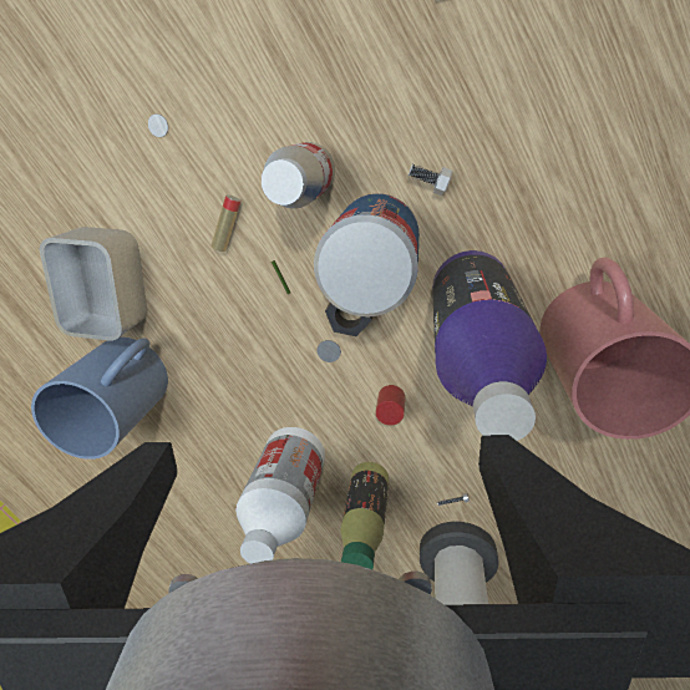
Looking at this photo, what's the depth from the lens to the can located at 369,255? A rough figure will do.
0.34 m
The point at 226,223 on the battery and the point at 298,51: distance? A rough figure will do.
0.15 m
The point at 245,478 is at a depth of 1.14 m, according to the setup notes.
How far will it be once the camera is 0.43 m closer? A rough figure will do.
0.71 m
